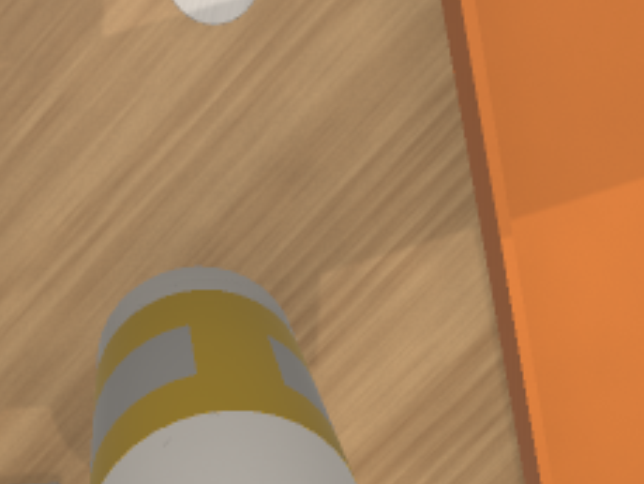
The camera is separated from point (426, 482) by 24.3 cm.
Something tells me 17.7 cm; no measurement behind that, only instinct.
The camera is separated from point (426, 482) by 24.3 cm.
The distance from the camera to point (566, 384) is 23.8 cm.
